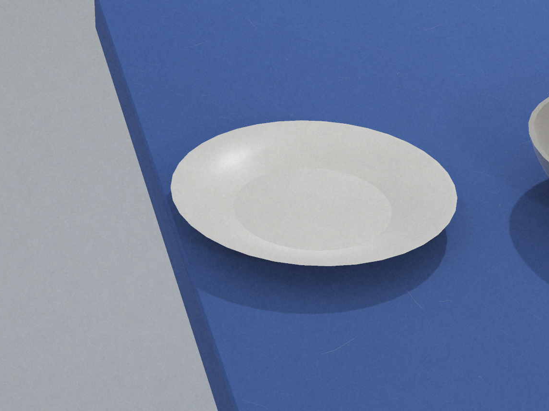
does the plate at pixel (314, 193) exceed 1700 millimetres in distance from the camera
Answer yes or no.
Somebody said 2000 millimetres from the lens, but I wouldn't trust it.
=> No
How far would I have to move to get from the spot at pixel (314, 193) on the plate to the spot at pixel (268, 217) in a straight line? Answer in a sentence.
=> The spot at pixel (314, 193) on the plate and the spot at pixel (268, 217) are 37 millimetres apart.
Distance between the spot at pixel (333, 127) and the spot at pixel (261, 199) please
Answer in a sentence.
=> The direct distance between the spot at pixel (333, 127) and the spot at pixel (261, 199) works out to 77 millimetres.
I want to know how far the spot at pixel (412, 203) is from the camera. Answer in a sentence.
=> The distance from the camera to the spot at pixel (412, 203) is 682 millimetres.
